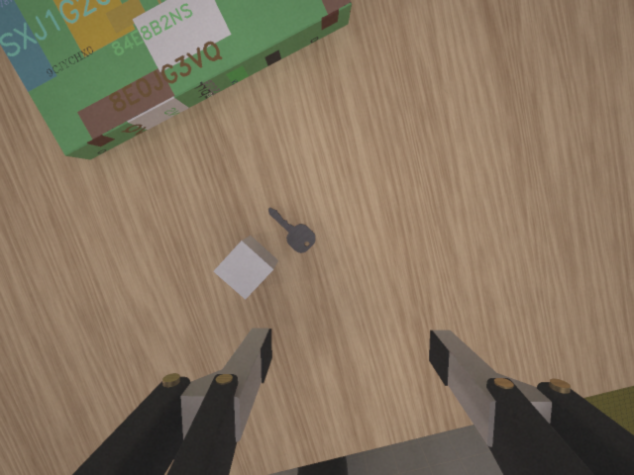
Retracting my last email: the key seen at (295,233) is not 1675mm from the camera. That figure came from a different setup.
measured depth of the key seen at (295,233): 240mm
